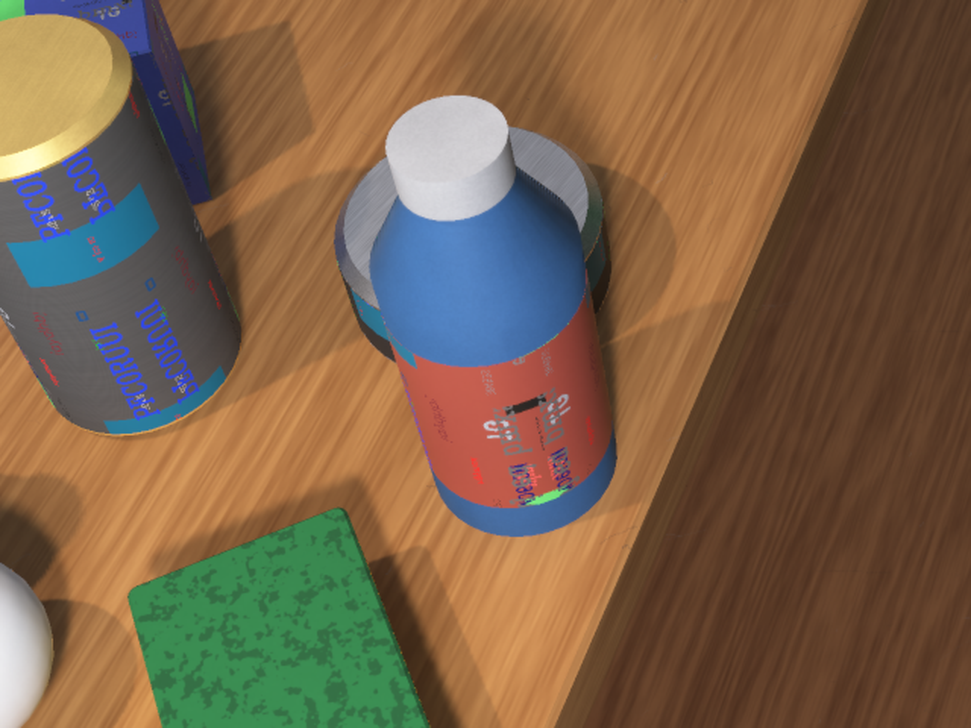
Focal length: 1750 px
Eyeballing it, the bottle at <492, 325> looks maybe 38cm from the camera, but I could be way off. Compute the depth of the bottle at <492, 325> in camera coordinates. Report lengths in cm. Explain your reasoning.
Actual size ≈ 5.4 cm
Edges: (388, 336), (590, 295)
Size in pixels = √((590 - 388)² + (336 - 295)²) = 206 px
Distance = focal length × actual size / size in pixels = 1750 × 5.4 / 206 = 45.9 cm
